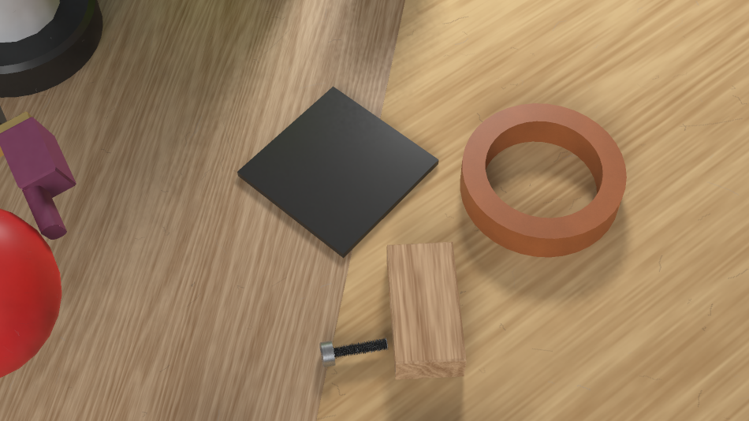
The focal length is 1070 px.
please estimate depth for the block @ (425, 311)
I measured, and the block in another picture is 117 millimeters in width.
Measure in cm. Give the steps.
Real span ≈ 4.2 cm
Edge pixels: (390, 313), (459, 308)
Span in the image = √((459 − 390)² + (313 − 308)²) = 69 px
Distance from the camera = focal length × real span ÷ span in the image = 1070 × 4.2 ÷ 69 = 65.1 cm
